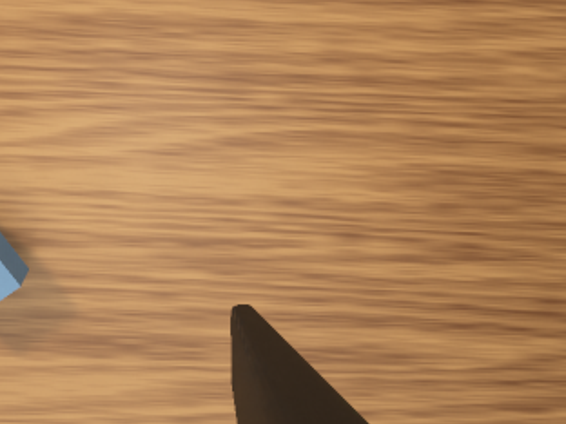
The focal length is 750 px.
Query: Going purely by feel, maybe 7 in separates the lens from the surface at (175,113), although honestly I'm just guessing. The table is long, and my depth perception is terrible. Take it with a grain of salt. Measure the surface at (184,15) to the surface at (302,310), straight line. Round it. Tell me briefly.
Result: About 4 in, straight-line.
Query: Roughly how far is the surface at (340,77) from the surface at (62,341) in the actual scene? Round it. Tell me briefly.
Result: It's about 5 in.
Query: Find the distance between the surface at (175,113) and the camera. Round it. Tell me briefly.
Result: Somewhere near 9 in.
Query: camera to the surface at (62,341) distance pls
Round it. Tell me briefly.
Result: The camera is 9 in from the surface at (62,341).
